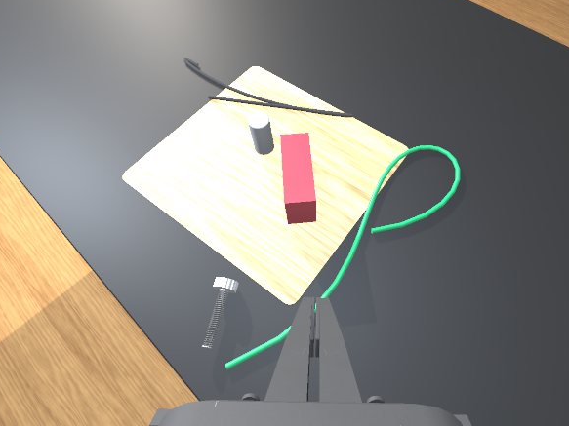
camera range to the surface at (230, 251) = 47 centimetres
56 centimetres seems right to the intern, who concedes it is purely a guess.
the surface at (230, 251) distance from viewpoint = 47 centimetres
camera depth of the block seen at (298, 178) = 44 centimetres
